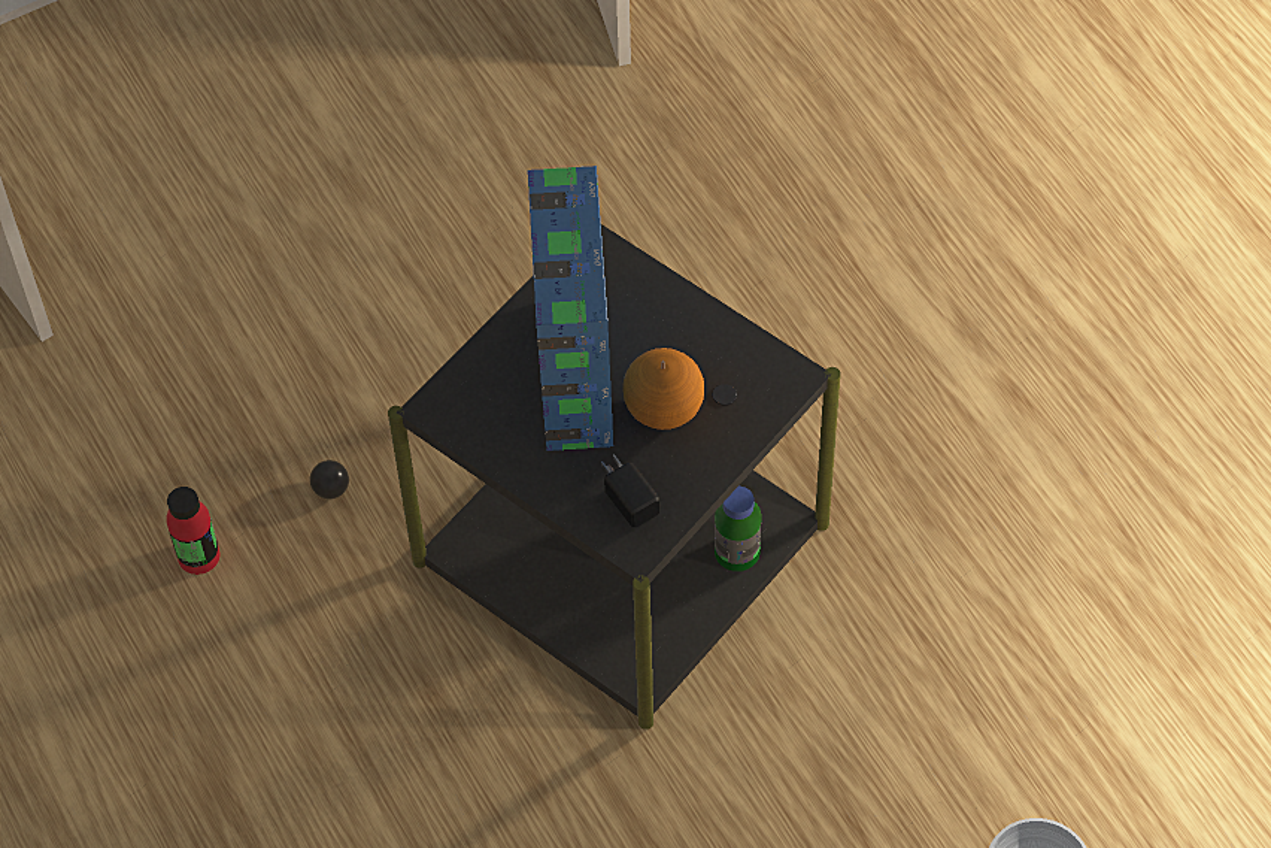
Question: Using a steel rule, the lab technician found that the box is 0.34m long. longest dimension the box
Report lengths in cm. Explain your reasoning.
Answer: True size ≈ 34.0 cm (as stated)
No estimate is needed, so the answer is 34.0 cm.
